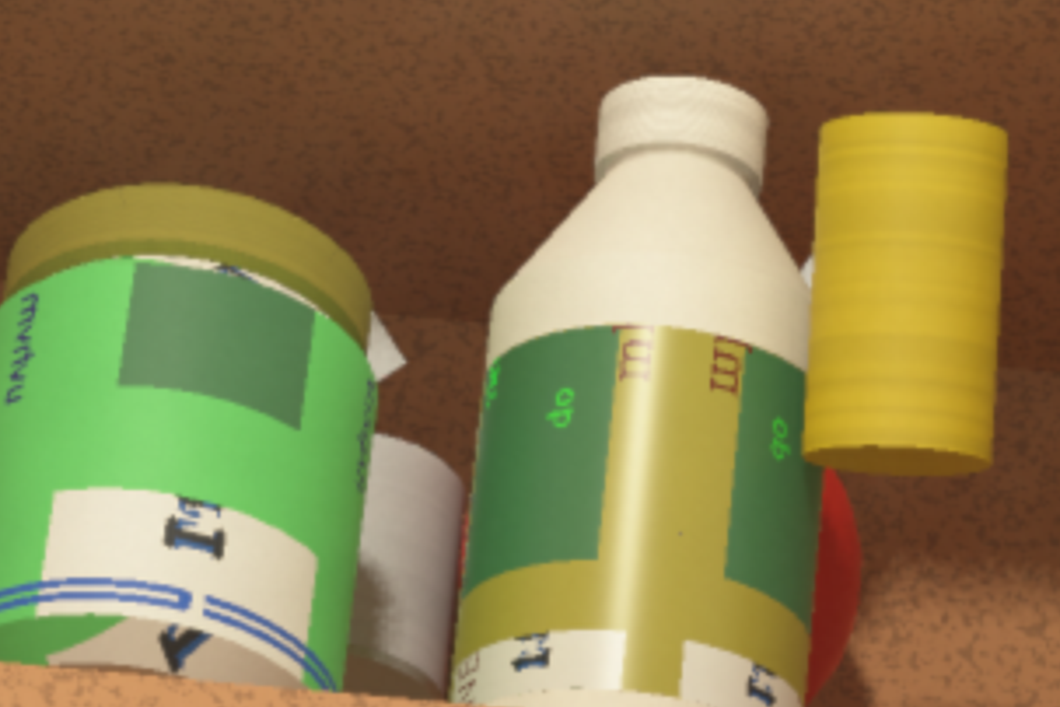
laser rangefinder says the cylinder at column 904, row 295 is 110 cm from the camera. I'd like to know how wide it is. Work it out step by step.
Distance from the camera = 110.0 cm (given)
Opposite edges: (814, 289), (999, 299)
Apparent span = sqrt((999 - 814)^2 + (299 - 289)^2) = 185 px
Focal length: about 6170 px
Physical span = distance from the camera * apparent span / focal length = 110.0 * 185 / 6170 = 3.3 cm
